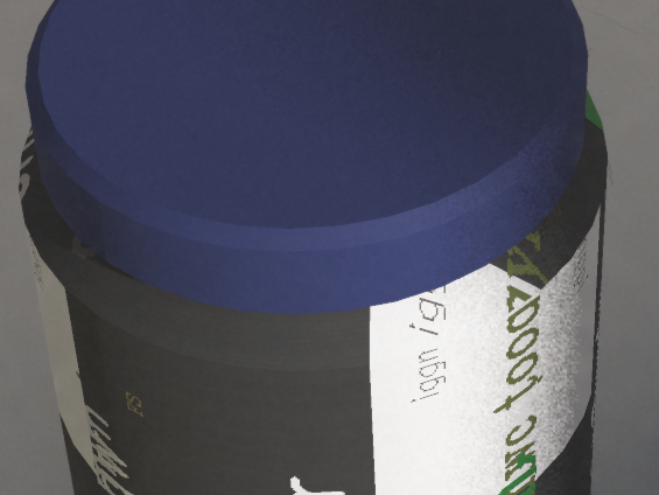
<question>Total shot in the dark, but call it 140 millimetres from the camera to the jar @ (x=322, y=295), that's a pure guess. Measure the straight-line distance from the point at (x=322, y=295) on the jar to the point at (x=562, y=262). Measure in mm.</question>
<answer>36 millimetres</answer>
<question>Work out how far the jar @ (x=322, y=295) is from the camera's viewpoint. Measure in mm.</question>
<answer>302 millimetres</answer>
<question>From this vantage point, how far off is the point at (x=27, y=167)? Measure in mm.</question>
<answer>335 millimetres</answer>
